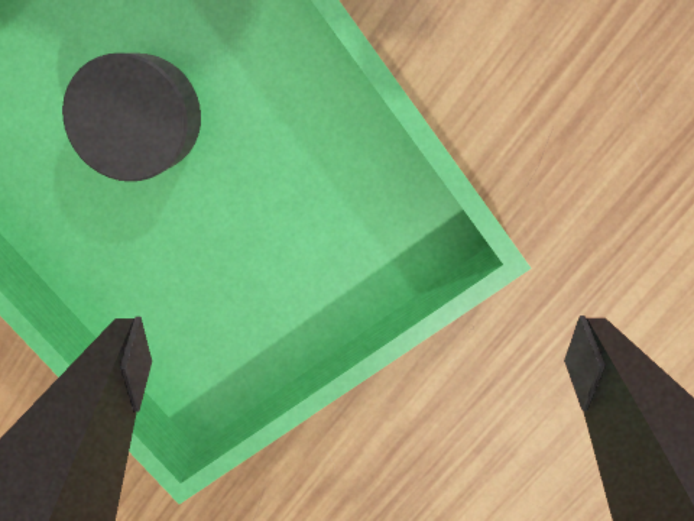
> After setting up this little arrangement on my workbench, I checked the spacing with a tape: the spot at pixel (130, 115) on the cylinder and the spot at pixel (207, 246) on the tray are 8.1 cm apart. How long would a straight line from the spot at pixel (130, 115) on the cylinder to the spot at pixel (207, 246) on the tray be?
8.1 cm
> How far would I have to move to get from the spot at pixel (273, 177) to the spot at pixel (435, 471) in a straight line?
19.6 cm
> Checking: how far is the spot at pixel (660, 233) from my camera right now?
35.2 cm
